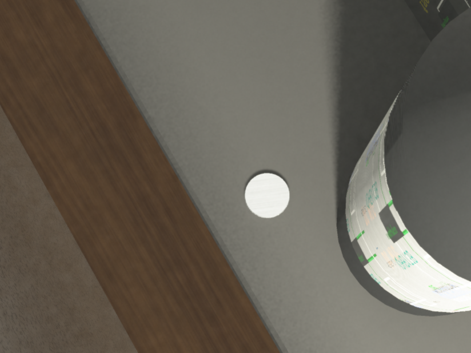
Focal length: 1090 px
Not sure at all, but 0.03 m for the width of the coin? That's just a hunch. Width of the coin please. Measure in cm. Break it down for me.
Depth ≈ 45.3 cm
Opposite edges: (244, 195), (289, 195)
Span in pixels = 289 - 244 = 45 px
Physical span = depth × span in pixels / focal length = 45.3 × 45 / 1090 = 1.9 cm
